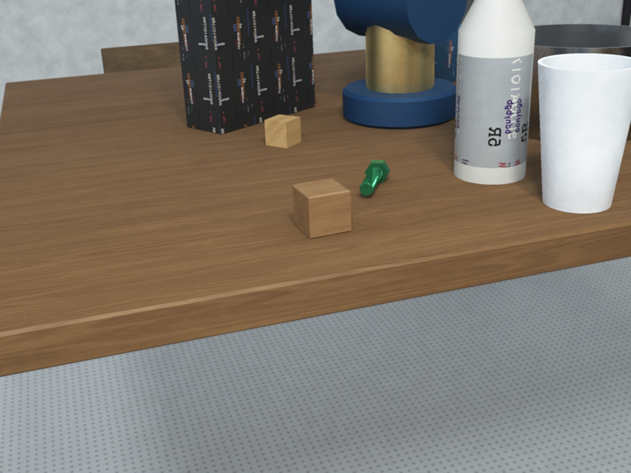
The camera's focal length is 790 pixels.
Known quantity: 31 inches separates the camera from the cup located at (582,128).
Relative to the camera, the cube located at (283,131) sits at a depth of 43 inches.
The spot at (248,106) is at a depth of 47.4 inches.
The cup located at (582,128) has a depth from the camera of 31 inches.
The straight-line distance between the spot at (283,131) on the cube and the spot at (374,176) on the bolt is 9 inches.
